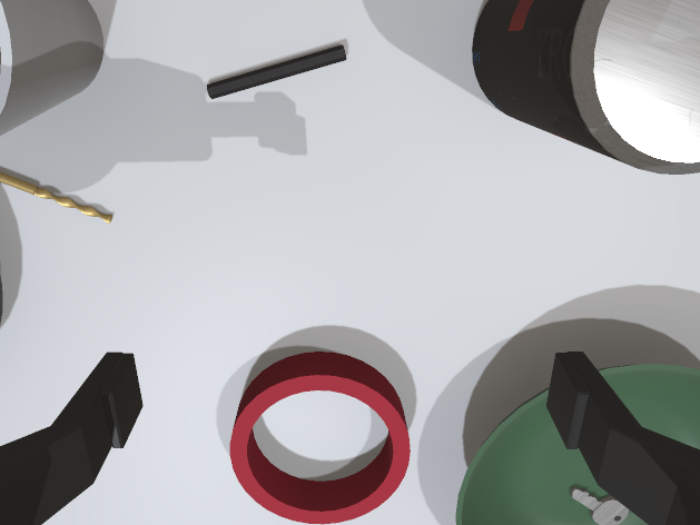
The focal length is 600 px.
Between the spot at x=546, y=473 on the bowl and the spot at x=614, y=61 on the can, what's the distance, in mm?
259 mm
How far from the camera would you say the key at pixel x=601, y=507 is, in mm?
347 mm
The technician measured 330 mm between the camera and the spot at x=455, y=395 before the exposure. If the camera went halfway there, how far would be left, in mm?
165 mm
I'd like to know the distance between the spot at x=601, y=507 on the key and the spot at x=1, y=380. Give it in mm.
347 mm
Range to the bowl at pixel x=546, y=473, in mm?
345 mm
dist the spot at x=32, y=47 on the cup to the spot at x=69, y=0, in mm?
58 mm
